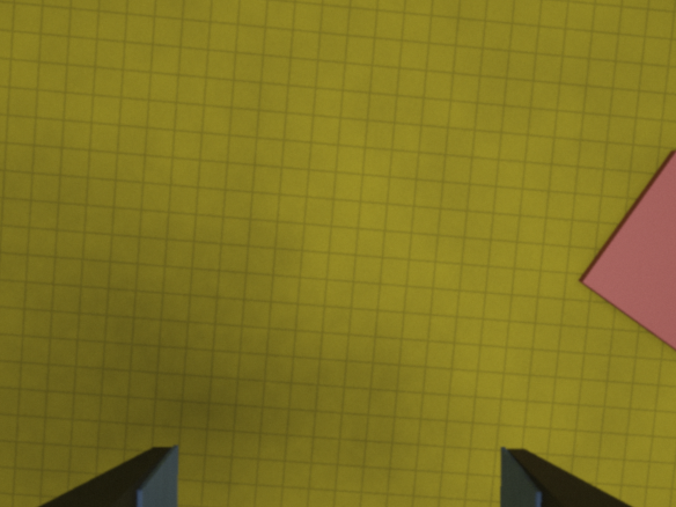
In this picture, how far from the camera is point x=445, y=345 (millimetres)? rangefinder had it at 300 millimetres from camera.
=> 300
